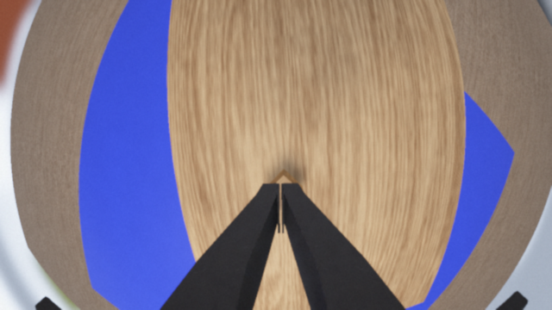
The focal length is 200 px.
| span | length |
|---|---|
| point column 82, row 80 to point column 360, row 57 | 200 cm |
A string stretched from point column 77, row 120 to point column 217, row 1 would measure 186.9 cm.
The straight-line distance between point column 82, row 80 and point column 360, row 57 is 200 cm.
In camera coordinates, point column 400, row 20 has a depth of 19.8 cm.
